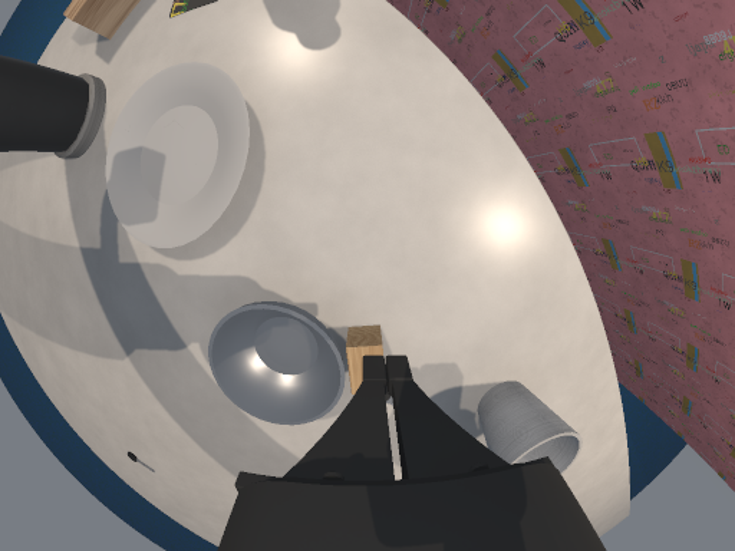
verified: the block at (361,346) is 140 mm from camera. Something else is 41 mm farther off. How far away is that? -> 181 mm.
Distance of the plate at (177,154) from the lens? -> 134 mm.
